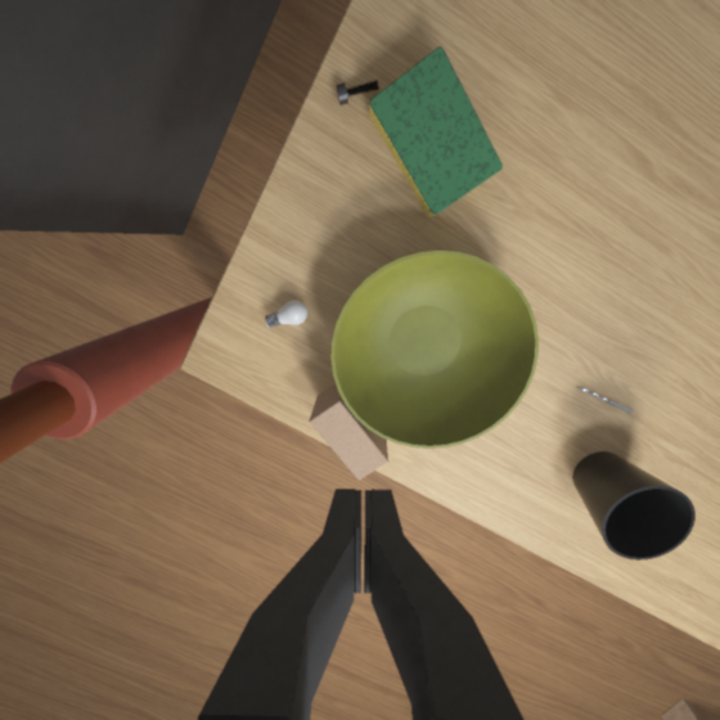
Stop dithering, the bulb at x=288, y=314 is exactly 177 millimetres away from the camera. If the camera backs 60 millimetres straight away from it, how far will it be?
237 millimetres.

